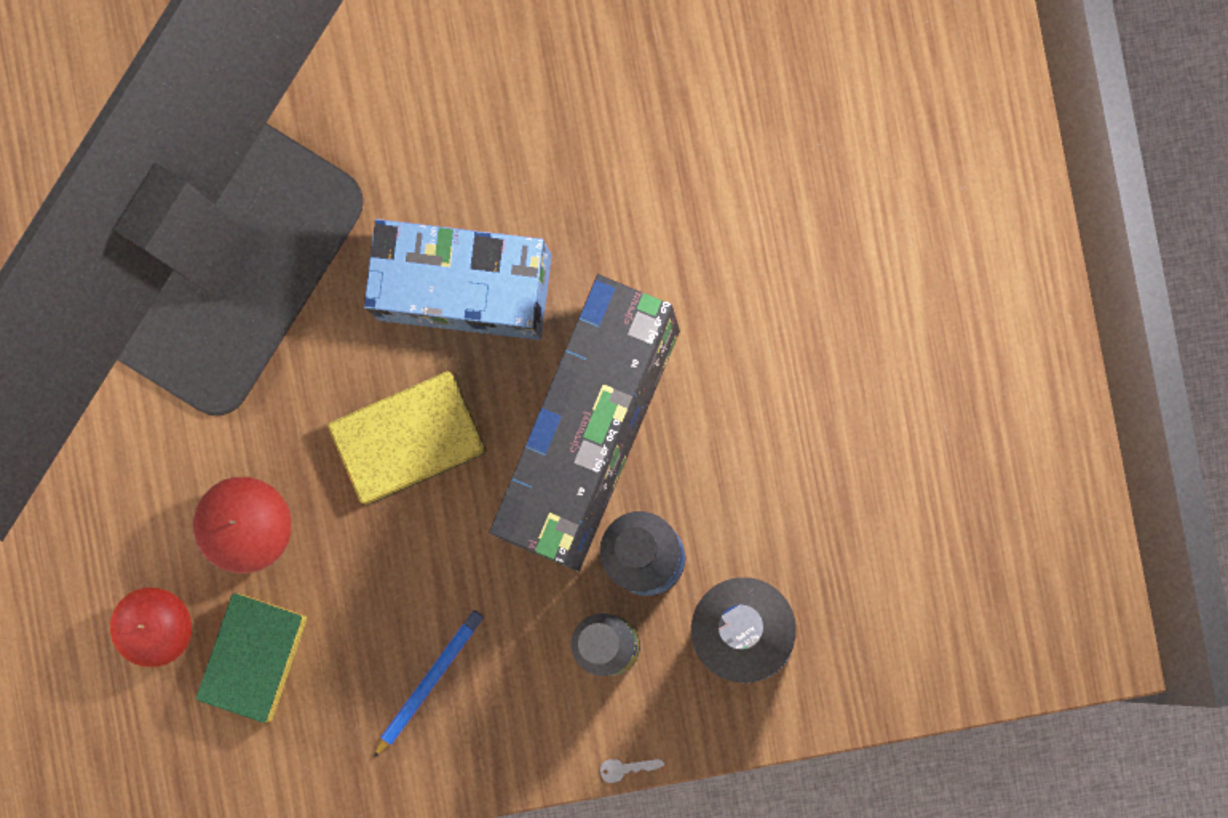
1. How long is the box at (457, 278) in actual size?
close to 0.4 feet
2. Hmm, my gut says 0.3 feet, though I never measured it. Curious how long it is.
0.4 feet or so.
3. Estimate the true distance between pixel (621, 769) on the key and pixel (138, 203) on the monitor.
About 1.9 feet, straight-line.
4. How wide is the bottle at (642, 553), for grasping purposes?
0.2 feet, roughly.
